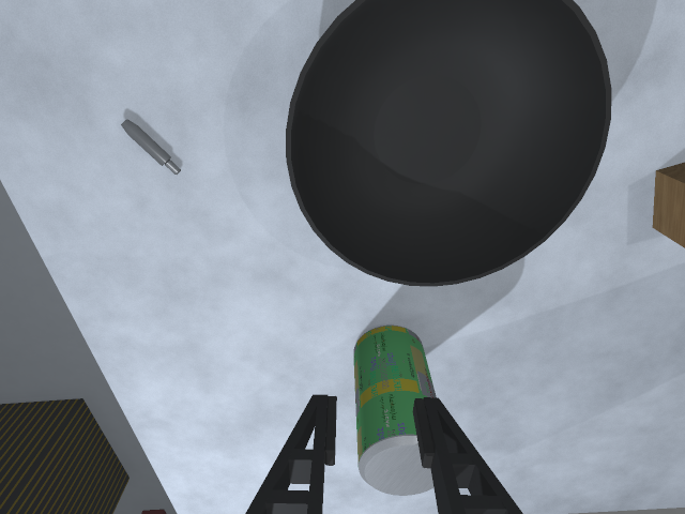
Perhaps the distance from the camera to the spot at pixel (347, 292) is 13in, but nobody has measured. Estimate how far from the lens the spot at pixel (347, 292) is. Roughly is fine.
Roughly 14in.

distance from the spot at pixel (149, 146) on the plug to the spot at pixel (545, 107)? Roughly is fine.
Roughly 10in.

